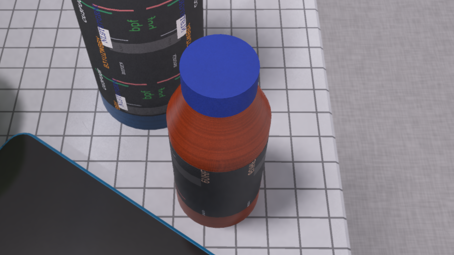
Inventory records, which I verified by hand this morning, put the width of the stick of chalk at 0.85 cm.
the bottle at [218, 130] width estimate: 4 cm
